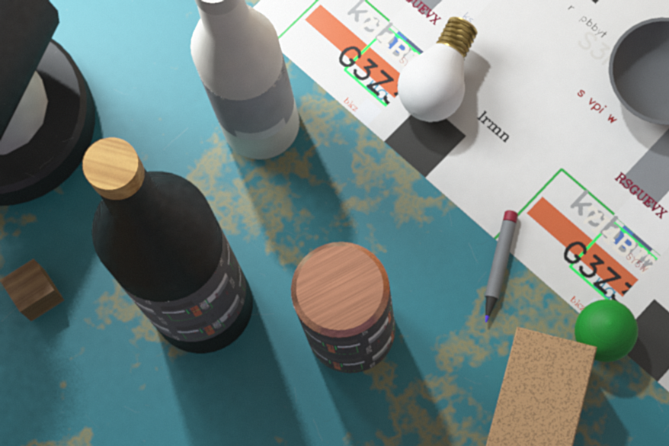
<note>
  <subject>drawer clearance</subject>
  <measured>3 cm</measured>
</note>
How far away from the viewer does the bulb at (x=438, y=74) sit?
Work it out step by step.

Actual size ≈ 4.2 cm
Endpoints: (409, 61), (464, 73)
Size in pixels = √((464 - 409)² + (73 - 61)²) = 56 px
Focal length ≈ 1410 px
Distance from the camera = focal length × actual size / size in pixels = 1410 × 4.2 / 56 = 105.8 cm
